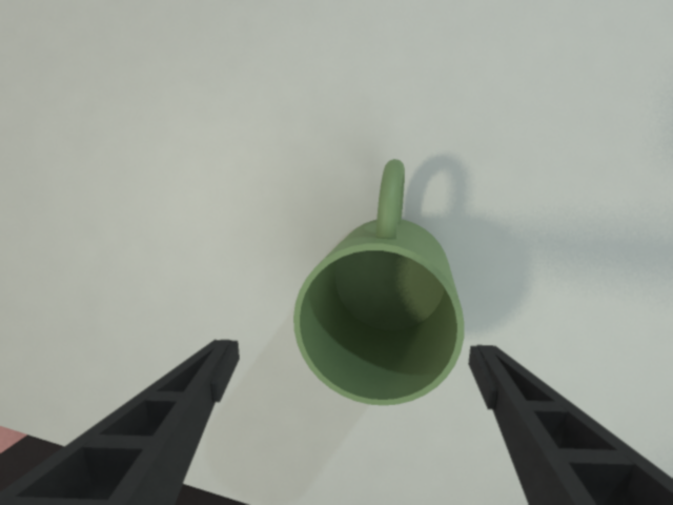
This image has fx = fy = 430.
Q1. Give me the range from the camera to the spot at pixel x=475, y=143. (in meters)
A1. The depth of the spot at pixel x=475, y=143 is 0.259 m.

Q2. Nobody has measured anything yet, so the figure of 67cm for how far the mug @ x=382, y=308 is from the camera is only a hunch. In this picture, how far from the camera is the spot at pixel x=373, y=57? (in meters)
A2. Along the camera's viewing axis, the spot at pixel x=373, y=57 is 0.26 m out.

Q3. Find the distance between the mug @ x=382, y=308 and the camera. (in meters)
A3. In camera coordinates, the mug @ x=382, y=308 has a depth of 0.287 m.

